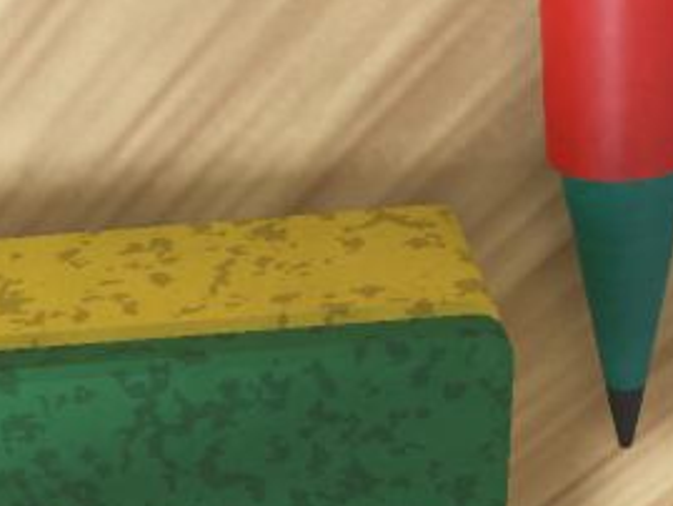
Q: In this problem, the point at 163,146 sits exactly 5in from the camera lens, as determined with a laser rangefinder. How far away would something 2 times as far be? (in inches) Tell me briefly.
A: It works out to 10in.
